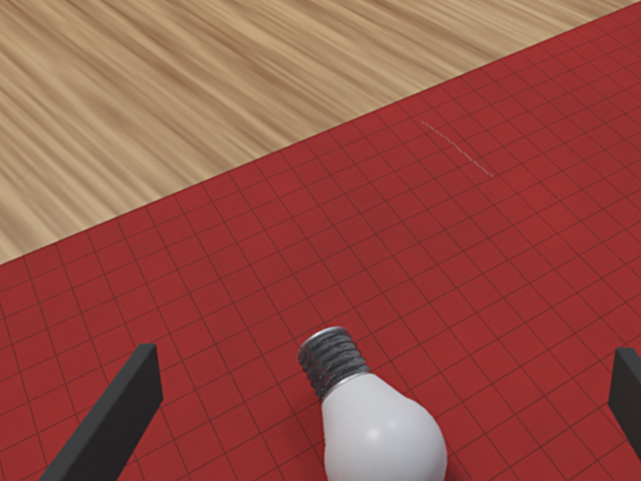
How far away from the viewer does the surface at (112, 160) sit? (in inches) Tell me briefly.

Approximately 8.2 in.

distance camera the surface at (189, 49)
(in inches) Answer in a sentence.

It's about 9.6 in away.

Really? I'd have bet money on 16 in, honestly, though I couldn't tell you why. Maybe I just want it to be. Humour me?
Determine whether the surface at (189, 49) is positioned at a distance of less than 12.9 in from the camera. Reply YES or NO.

YES

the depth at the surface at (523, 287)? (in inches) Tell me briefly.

Close to 6.6 in.

